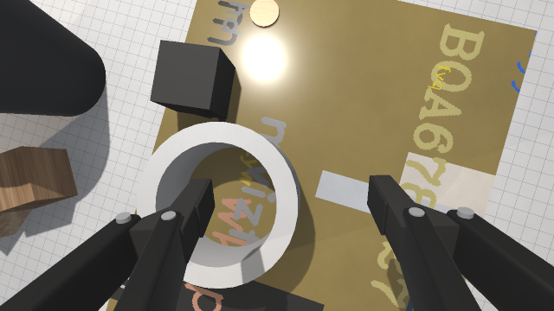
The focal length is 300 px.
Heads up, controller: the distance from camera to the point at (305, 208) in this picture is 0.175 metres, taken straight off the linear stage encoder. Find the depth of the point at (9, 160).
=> 0.163 metres
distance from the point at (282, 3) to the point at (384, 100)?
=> 0.083 metres
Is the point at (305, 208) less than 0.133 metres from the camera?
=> No
